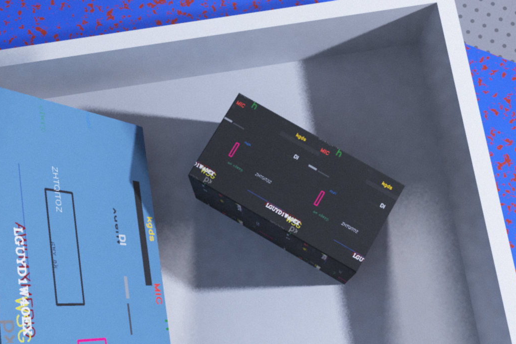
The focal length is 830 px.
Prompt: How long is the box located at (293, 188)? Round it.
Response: It measures roughly 0.12 m.

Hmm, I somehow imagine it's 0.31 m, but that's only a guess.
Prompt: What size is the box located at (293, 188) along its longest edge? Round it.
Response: Estimated 0.12 m.

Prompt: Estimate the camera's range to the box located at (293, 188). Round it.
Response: Close to 0.53 m.

